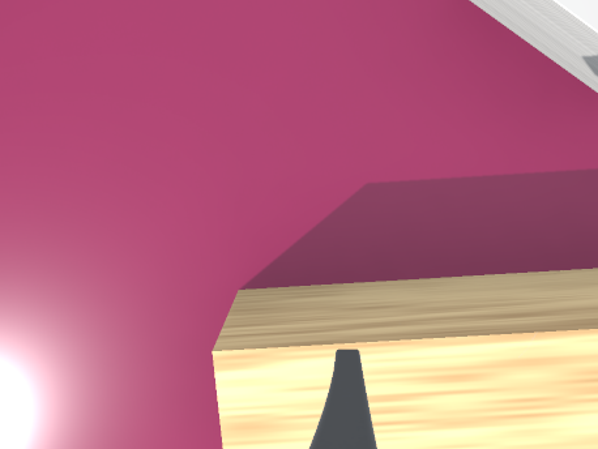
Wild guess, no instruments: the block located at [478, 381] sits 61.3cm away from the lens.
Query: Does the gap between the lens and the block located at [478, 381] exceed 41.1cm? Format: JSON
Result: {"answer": false}
